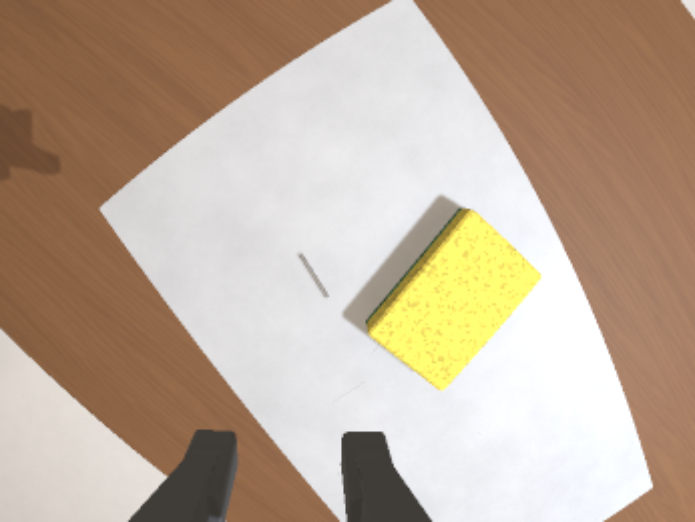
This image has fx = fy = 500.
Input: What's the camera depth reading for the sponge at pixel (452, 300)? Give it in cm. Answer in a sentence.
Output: I'd say 34.2 centimetres.
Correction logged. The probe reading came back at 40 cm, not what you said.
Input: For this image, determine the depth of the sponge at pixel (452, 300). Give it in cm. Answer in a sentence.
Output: It's 40 centimetres away.
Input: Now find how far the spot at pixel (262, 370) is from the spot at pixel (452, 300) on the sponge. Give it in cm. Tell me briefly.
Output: 18.2 centimetres
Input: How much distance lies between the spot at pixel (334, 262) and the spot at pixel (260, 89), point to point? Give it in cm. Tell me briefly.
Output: Straight line: 16 centimetres.
